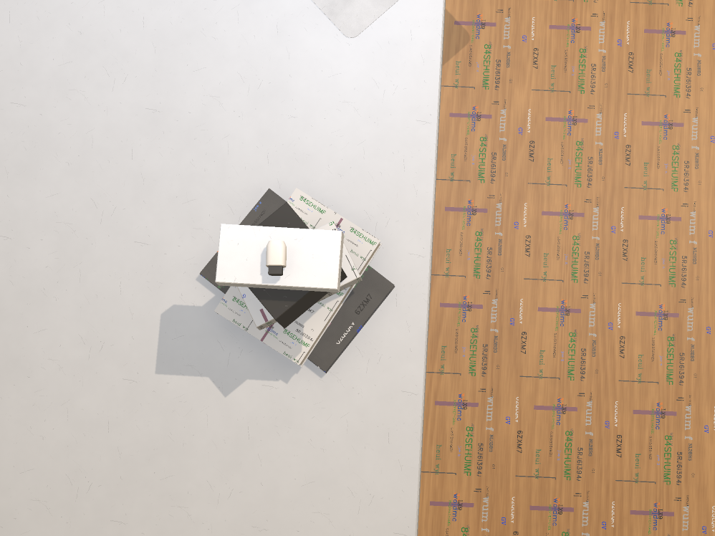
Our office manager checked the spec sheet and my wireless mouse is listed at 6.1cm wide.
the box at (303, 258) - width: 7cm
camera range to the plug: 182cm
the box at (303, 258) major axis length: 15cm
